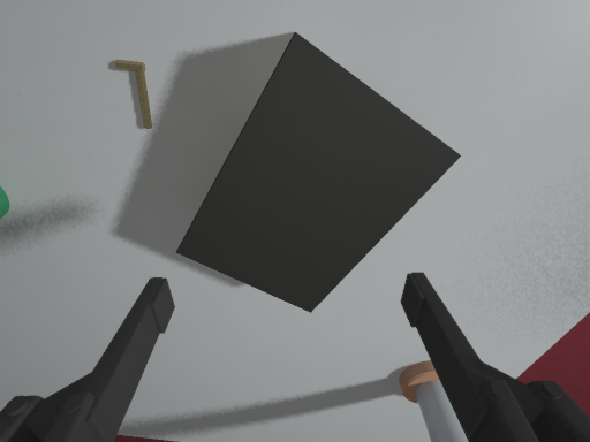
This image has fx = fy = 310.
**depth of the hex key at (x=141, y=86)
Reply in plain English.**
The range from the camera to the hex key at (x=141, y=86) is 0.254 meters.

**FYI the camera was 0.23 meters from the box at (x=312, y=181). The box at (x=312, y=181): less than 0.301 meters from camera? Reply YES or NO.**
YES.

